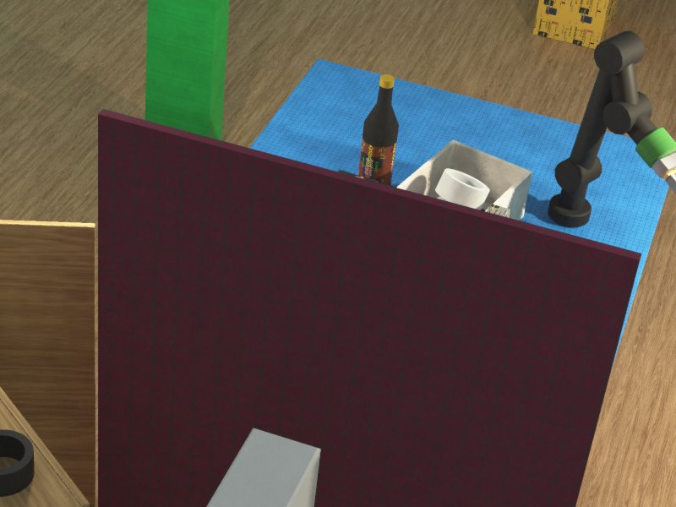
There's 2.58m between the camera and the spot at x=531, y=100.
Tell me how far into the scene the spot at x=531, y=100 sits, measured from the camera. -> 2.58m
